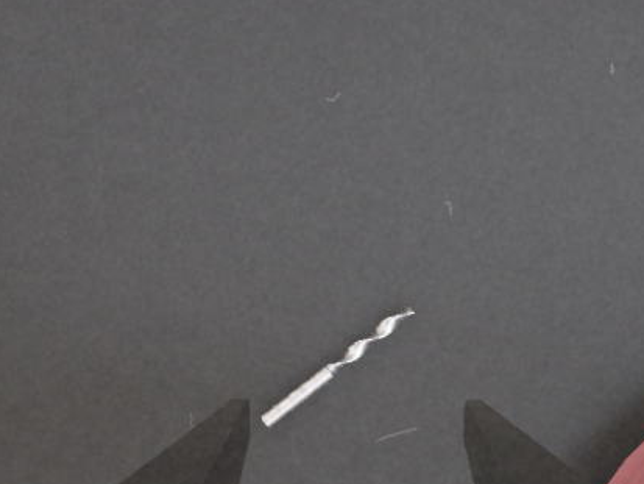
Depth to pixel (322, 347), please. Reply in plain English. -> Measured from the camera, pixel (322, 347) is 240 mm away.
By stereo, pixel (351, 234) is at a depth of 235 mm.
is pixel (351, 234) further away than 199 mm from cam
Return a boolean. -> True
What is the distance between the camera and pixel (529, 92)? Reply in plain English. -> The range from the camera to pixel (529, 92) is 241 mm.
